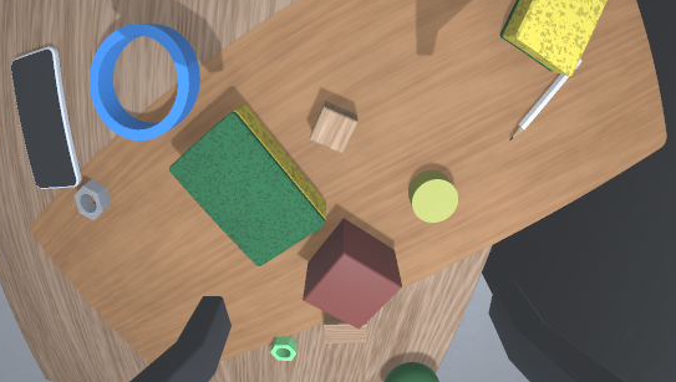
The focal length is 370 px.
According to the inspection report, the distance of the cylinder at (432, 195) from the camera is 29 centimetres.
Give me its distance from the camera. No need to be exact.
29 centimetres
